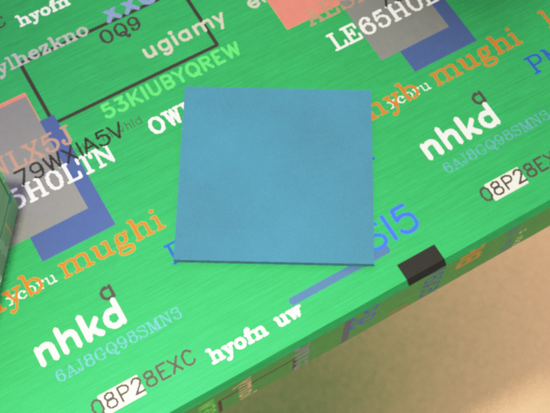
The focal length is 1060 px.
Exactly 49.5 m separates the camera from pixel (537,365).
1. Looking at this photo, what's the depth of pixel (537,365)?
49.5 m can't be right. It looks like about 49.5in.
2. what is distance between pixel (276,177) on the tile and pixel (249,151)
~0.6in
